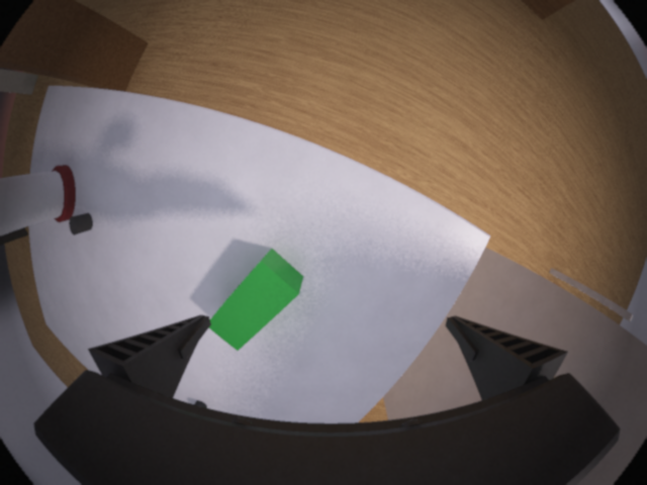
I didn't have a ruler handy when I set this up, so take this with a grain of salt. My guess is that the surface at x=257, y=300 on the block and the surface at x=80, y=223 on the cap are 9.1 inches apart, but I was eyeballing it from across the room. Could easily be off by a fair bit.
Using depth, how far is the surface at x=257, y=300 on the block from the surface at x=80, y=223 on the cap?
The Euclidean distance from the surface at x=257, y=300 on the block to the surface at x=80, y=223 on the cap measures 10.8 inches.
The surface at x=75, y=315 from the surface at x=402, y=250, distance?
The 3D distance between the surface at x=75, y=315 and the surface at x=402, y=250 comes to 23.2 inches.
